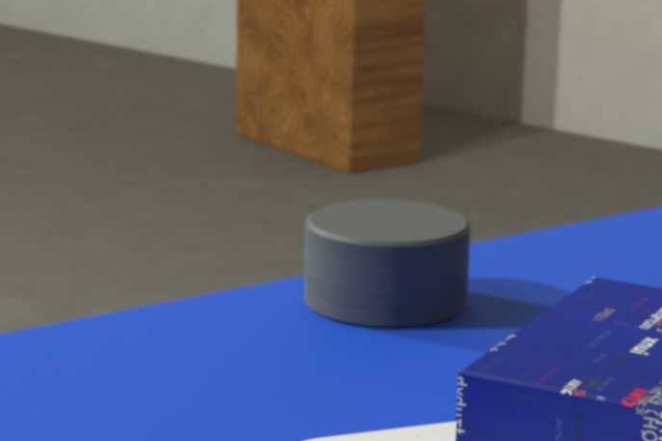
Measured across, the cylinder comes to 0.045 m.
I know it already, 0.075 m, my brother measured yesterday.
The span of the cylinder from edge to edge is 0.075 m.
